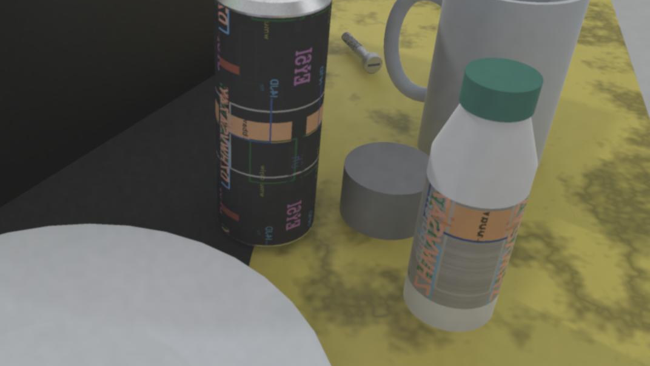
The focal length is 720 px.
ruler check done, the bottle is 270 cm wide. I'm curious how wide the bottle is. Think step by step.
270 cm can't be right, so I'll go by the picture.
Distance ≈ 30.5 cm
Edge pixels: (425, 179), (524, 208)
Size in pixels = √((524 − 425)² + (208 − 179)²) = 103 px
True size = distance × size in pixels / focal length = 30.5 × 103 / 720 = 4.4 cm
